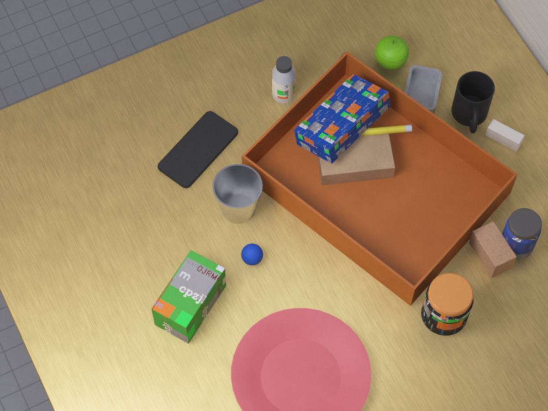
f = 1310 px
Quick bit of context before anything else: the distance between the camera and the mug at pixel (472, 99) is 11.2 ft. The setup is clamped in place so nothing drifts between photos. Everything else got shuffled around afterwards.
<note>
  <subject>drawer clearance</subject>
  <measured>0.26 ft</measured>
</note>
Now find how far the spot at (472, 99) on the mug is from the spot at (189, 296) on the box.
3.1 ft
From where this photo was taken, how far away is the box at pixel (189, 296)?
Depth: 10 ft.
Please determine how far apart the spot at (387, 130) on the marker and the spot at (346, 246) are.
Straight line: 1.1 ft.
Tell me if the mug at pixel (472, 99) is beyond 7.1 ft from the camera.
yes
